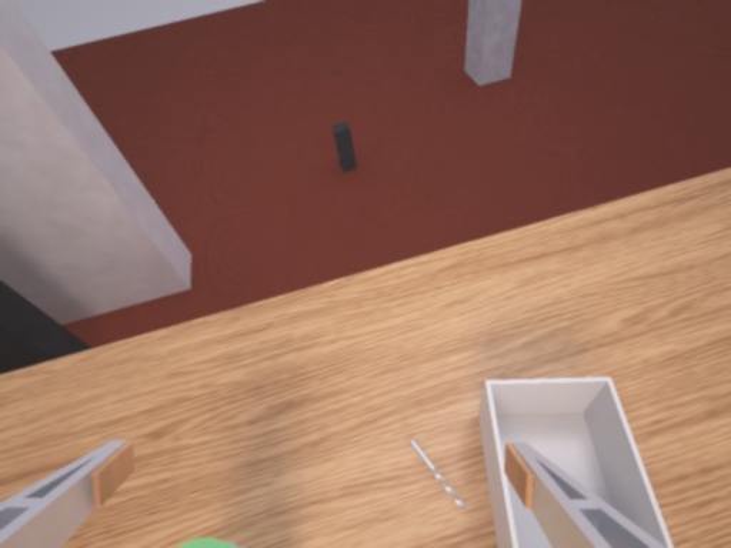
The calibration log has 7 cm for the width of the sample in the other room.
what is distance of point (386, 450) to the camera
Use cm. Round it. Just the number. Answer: 40
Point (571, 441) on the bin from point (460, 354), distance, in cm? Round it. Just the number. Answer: 13
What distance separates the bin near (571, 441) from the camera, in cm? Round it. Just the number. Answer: 38
